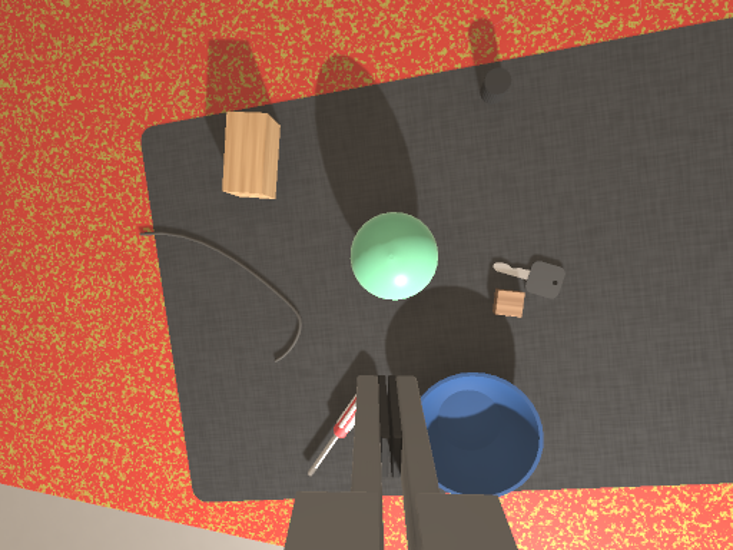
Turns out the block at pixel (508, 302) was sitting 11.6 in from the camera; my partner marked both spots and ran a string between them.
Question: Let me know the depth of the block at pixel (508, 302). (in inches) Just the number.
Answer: 11.6

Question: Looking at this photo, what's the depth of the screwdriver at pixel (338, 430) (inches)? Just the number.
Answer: 12.5

